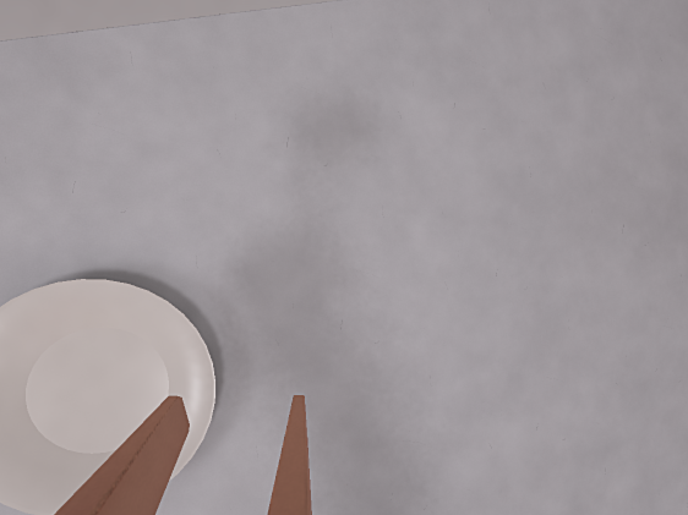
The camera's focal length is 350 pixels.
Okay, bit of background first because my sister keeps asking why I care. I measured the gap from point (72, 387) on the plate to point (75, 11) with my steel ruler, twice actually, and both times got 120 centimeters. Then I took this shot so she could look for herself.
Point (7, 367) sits 24 centimeters from the camera.
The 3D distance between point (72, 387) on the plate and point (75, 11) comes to 120 centimeters.
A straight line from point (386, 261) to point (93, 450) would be 27 centimeters long.
